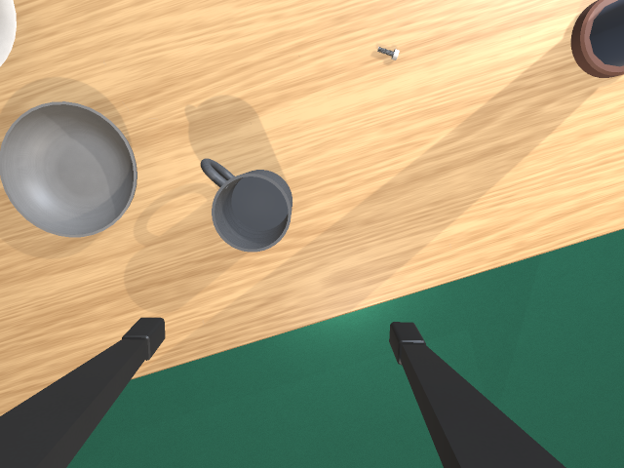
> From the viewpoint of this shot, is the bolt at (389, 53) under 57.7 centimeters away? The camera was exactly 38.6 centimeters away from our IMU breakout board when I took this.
Yes
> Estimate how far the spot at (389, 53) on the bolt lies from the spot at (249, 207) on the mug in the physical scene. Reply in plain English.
roughly 24.3 centimeters
